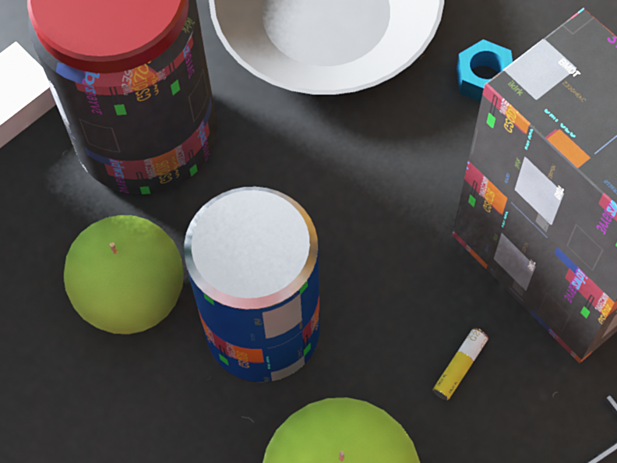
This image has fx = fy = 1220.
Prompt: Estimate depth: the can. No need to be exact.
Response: 59 cm

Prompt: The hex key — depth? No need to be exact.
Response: 67 cm

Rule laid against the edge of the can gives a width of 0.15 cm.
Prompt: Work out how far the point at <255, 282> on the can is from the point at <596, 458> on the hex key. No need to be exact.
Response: 22 cm

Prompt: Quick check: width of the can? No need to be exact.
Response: I think there's been a mix-up: it looks like 6 cm, not 0.15 cm.

